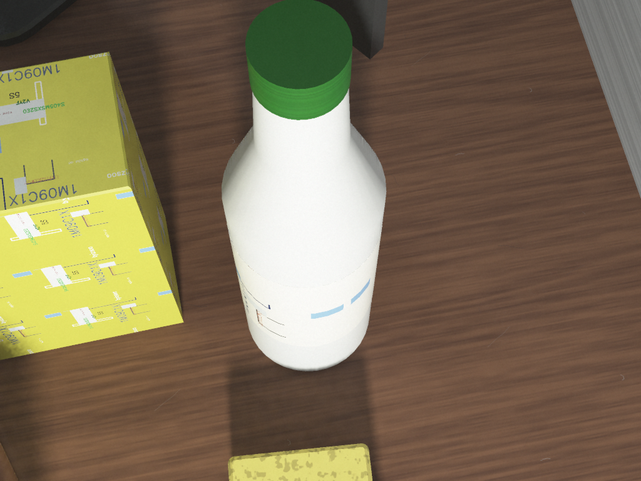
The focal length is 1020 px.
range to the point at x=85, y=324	468 mm
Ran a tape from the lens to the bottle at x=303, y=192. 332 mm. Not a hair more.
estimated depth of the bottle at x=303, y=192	332 mm
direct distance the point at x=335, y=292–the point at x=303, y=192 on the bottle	71 mm
